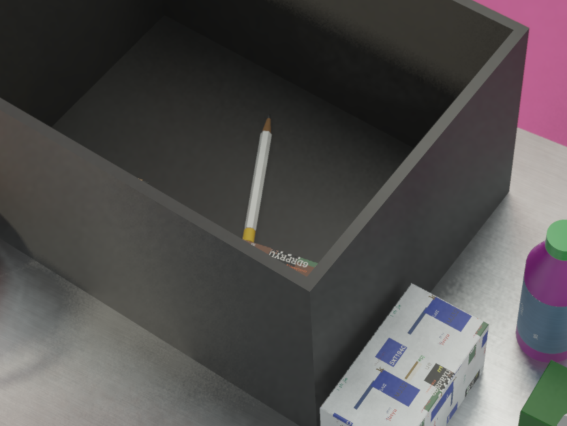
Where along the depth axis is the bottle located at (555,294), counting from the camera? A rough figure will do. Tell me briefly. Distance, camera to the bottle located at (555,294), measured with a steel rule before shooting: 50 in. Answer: No need to estimate: it's 50 in.
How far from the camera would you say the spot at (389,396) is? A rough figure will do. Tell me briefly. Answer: 49 in from the camera.
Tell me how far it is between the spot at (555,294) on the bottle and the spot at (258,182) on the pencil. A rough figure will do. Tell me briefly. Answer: Straight line: 13 in.
